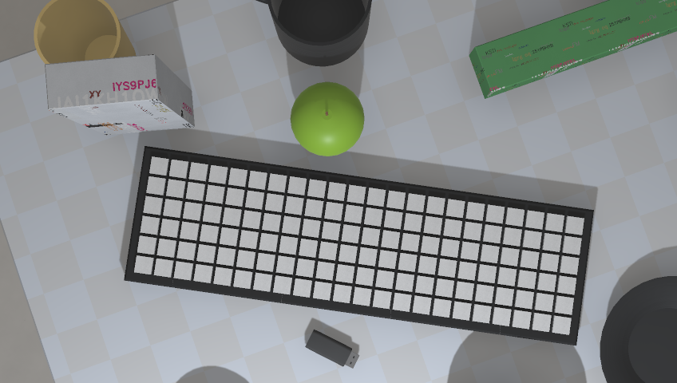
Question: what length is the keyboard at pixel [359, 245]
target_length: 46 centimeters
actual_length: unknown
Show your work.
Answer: Distance from the camera ≈ 83.4 cm
Edge pixels: (134, 213), (584, 277)
Span in pixels = sqrt((584 - 134)^2 + (277 - 213)^2) = 455 px
Focal length ≈ 880 px
True span = distance from the camera * span in pixels / focal length = 83.4 * 455 / 880 = 43.1 cm
